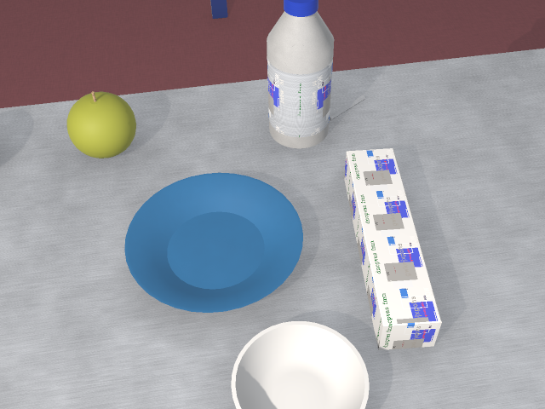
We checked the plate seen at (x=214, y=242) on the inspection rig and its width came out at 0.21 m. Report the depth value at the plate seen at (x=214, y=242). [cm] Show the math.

Actual size = 21.0 cm (as stated)
Endpoints: (125, 242), (302, 242)
Size in pixels = 302 - 125 = 177 px
Focal length: about 650 px
Depth = focal length * actual size / size in pixels = 650 * 21.0 / 177 = 77.1 cm
